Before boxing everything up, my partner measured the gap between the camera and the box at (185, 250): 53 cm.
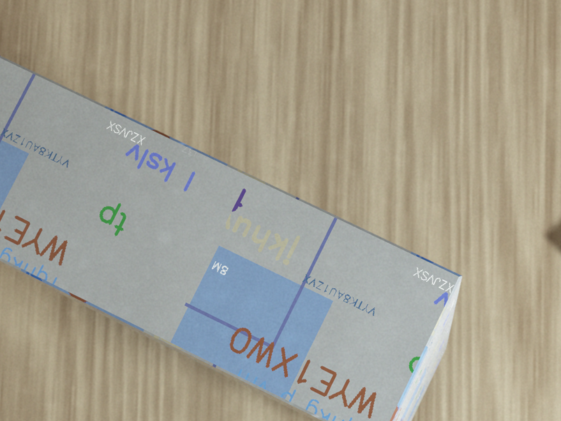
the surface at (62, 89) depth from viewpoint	54.2 cm
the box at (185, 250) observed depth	53 cm
